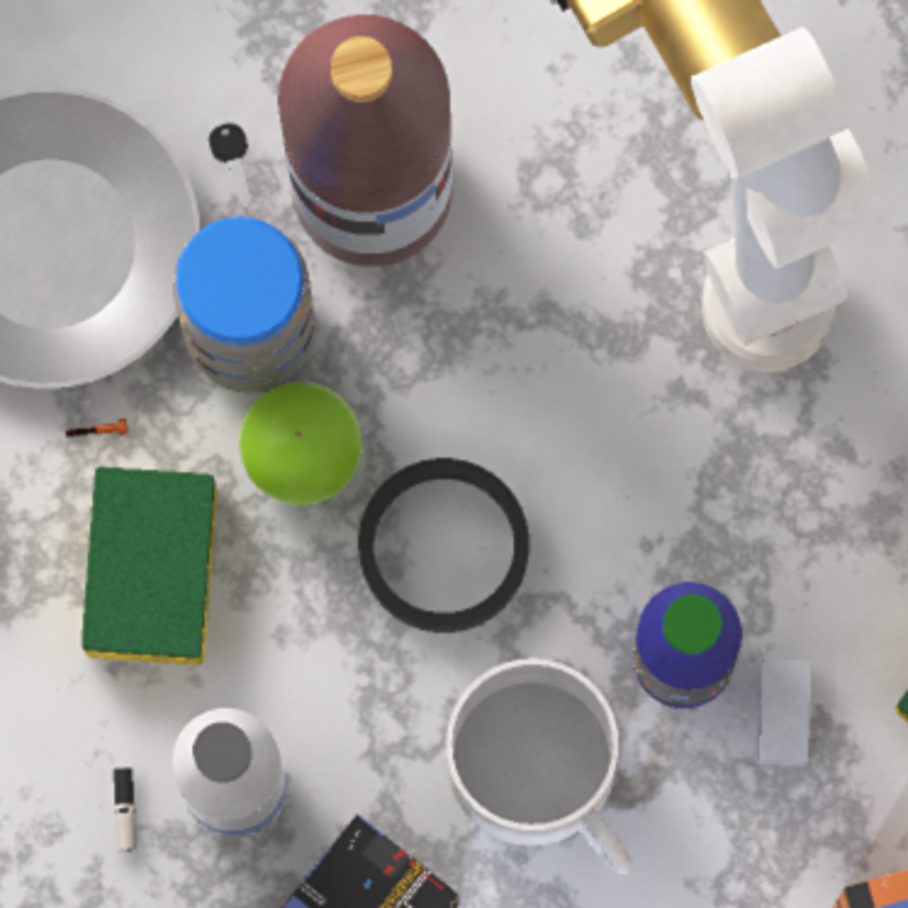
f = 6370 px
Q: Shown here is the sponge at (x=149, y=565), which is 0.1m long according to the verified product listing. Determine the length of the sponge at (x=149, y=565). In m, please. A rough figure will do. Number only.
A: 0.1
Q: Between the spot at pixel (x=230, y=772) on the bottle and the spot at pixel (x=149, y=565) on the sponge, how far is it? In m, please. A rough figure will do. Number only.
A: 0.2
